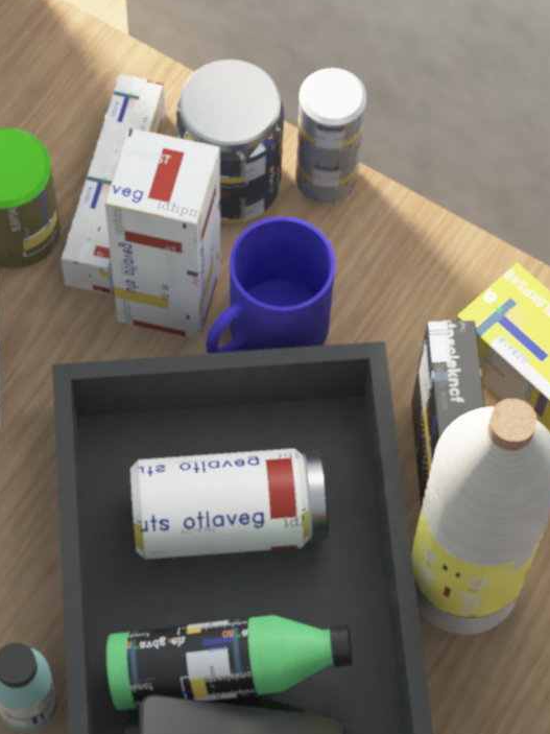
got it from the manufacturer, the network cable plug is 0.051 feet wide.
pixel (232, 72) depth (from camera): 5.4 feet
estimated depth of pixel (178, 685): 4.9 feet
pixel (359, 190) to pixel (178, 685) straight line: 1.6 feet
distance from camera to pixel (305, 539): 5.1 feet
